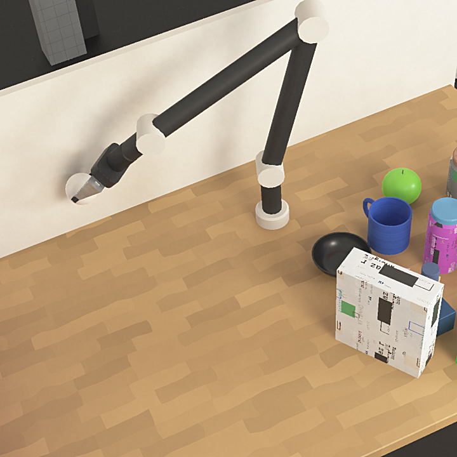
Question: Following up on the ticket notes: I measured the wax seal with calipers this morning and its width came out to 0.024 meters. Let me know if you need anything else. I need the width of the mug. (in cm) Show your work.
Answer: Depth ≈ 175.5 cm
Edge pixels: (368, 226), (411, 225)
Size in the image = sqrt((411 - 368)^2 + (226 - 225)^2) = 43 px
Focal length ≈ 890 px
True size = depth * size in the image / focal length = 175.5 * 43 / 890 = 8.5 cm
